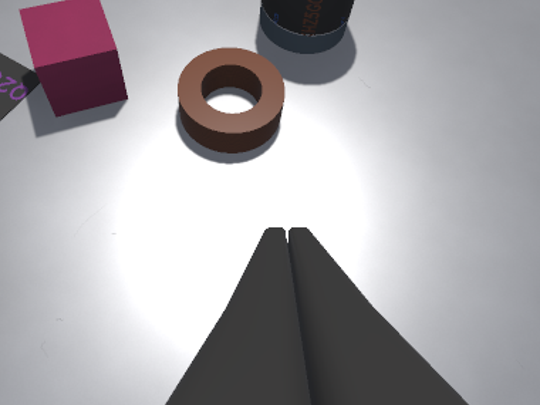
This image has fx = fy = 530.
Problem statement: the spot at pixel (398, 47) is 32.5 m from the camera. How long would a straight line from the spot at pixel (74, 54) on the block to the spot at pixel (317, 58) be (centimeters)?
13.8 cm.
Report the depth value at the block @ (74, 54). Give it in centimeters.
25 cm.
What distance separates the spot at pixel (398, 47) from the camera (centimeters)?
It looks closer to 32.5 cm, so I'd double-check that 32.5 m.
